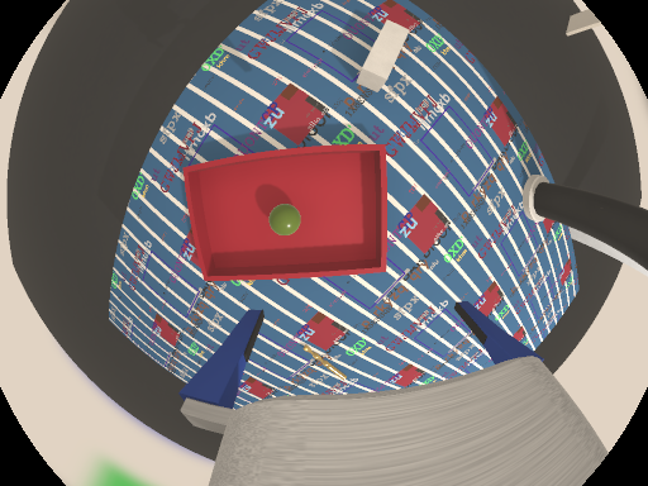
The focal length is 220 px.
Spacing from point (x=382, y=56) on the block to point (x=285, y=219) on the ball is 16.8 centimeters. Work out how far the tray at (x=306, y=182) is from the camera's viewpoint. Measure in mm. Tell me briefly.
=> 200 mm.
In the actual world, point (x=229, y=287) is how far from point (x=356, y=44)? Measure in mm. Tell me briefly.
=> 299 mm
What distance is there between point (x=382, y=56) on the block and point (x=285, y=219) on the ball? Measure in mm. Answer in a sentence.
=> I get 168 mm.
